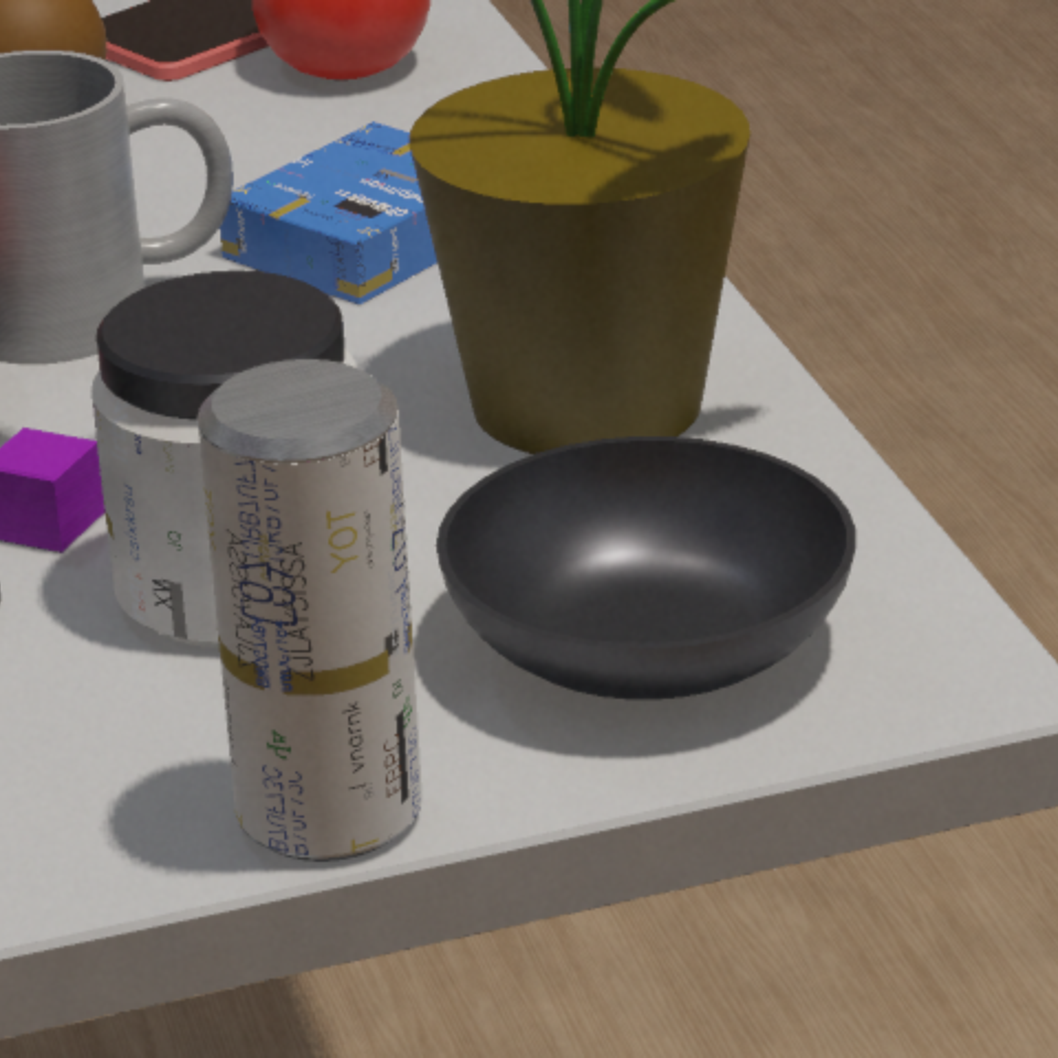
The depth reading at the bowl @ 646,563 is 41.5 inches.
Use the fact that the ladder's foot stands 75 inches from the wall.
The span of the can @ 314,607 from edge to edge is 2 inches.
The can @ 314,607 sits 34.8 inches from the camera.
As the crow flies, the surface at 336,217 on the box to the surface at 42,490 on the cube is 8.4 inches.
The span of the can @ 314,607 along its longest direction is 5.5 inches.
